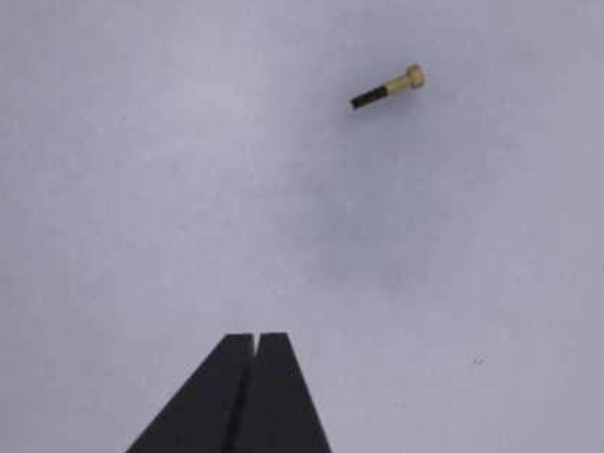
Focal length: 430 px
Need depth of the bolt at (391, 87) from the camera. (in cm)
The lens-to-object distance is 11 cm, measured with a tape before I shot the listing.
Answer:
Relative to the camera, the bolt at (391, 87) sits at a depth of 11 cm.
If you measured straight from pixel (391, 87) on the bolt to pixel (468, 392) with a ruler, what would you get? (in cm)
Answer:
Between pixel (391, 87) on the bolt and pixel (468, 392), the distance is 10.2 cm.
